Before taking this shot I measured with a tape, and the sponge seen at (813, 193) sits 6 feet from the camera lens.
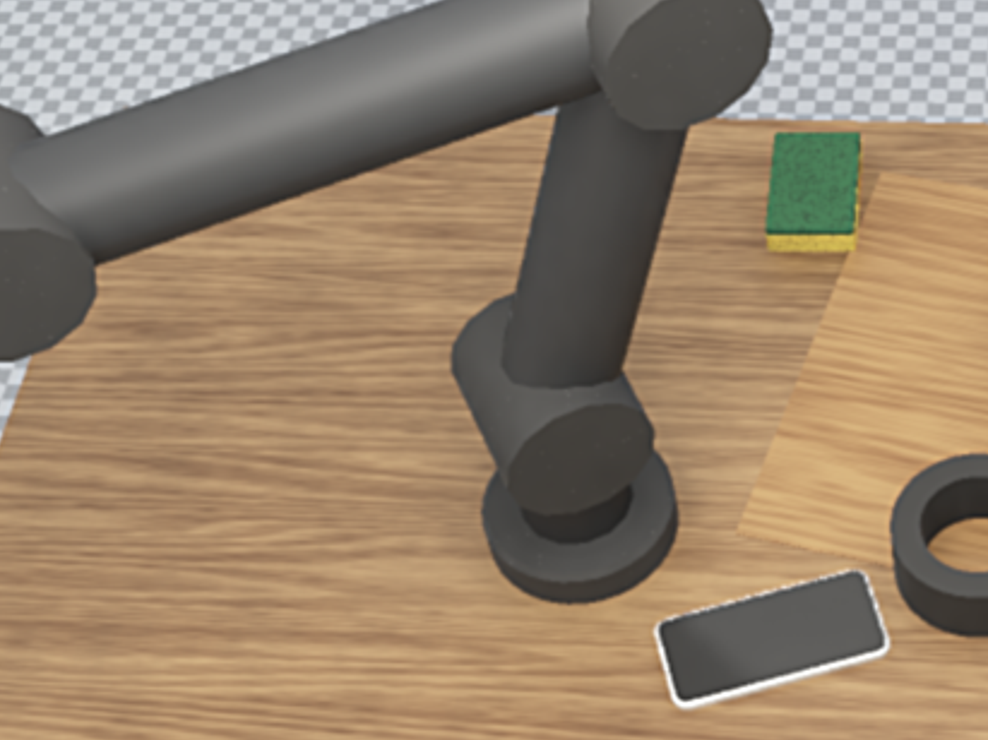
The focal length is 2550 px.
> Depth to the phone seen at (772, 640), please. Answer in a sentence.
It's 5.3 feet away.
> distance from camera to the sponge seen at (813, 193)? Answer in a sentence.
You said it's 6 feet.
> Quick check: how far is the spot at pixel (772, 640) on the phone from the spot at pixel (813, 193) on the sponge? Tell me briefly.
1.2 feet
